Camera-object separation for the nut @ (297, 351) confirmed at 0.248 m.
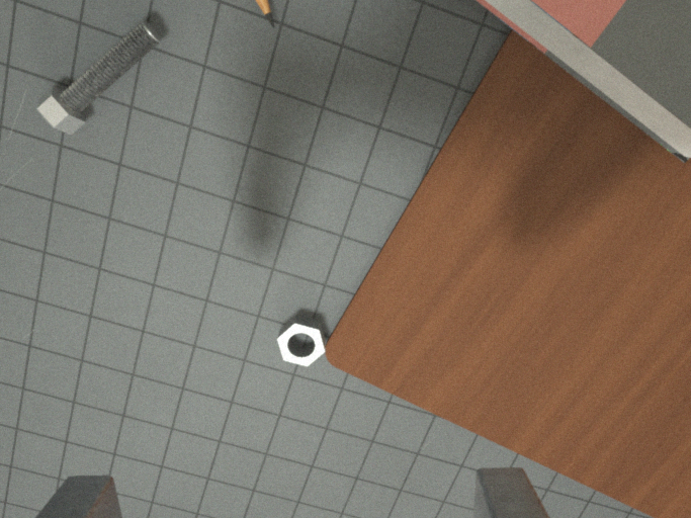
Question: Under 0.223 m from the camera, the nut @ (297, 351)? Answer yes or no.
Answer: No.

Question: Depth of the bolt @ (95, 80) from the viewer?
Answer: 0.203 m.

